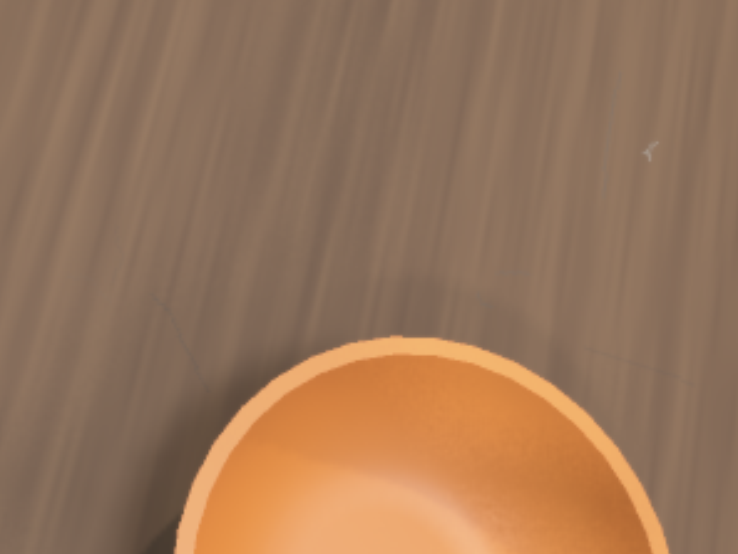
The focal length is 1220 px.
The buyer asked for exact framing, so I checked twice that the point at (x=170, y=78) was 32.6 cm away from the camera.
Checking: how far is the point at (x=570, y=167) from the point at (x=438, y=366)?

Roughly 9.4 cm.

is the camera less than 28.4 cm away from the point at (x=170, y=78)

No.

